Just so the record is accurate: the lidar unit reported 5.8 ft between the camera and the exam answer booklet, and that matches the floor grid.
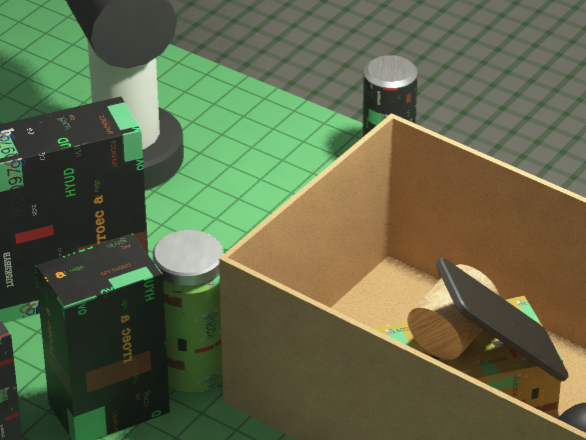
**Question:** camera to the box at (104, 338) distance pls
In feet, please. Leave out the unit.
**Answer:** 6.5

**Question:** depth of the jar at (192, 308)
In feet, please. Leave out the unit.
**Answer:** 6.6

